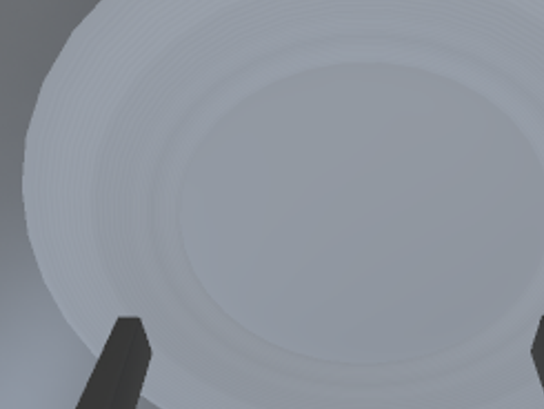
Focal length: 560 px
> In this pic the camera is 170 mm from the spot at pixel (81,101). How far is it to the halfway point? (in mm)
85
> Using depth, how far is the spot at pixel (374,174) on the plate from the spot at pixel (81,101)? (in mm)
95
